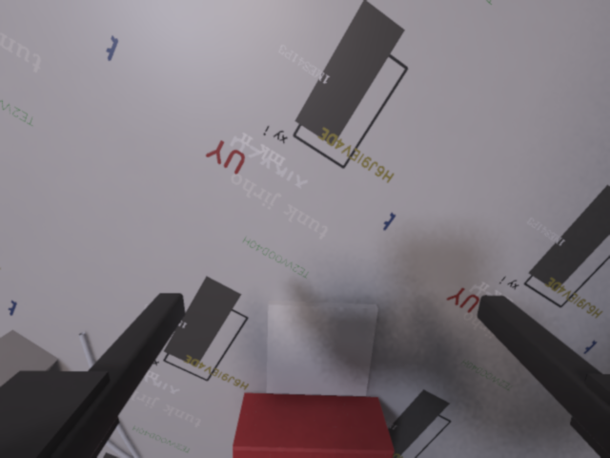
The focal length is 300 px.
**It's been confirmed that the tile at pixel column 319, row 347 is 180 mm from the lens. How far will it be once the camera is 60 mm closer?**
It works out to 120 mm.

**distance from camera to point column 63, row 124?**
The depth of point column 63, row 124 is 146 mm.

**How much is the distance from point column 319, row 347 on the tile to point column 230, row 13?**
Between point column 319, row 347 on the tile and point column 230, row 13, the distance is 180 mm.

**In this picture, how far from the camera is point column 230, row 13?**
Point column 230, row 13 is at a depth of 134 mm.

